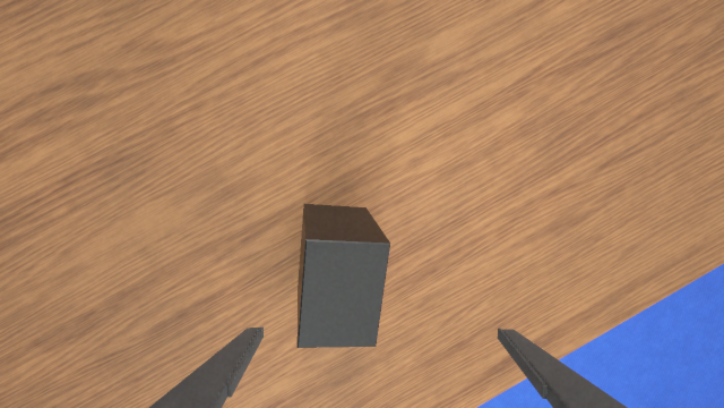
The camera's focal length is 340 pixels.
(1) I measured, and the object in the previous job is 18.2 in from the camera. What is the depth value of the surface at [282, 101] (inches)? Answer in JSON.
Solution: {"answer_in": 9.5}
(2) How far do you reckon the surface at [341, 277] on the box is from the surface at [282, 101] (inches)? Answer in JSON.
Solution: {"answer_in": 5.1}
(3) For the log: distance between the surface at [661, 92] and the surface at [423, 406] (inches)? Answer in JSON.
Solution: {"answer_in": 14}
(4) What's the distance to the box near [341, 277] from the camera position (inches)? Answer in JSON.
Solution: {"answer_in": 7.8}
